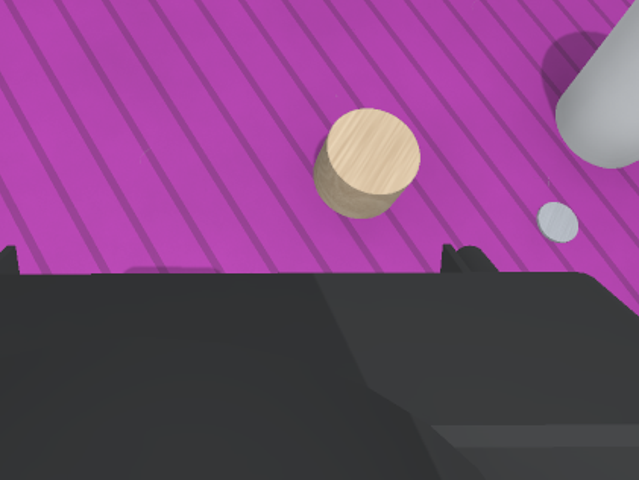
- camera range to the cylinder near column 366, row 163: 25.9 cm
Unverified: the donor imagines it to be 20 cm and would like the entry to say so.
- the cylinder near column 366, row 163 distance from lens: 25.9 cm
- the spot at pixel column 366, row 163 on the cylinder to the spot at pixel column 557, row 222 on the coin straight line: 10.3 cm
